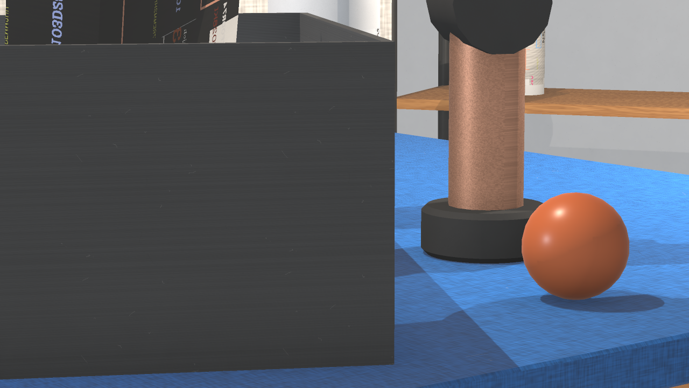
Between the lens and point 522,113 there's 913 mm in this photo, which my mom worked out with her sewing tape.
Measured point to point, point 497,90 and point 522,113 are 24 mm apart.
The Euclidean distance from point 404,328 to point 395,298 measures 65 mm.
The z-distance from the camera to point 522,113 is 913 mm.
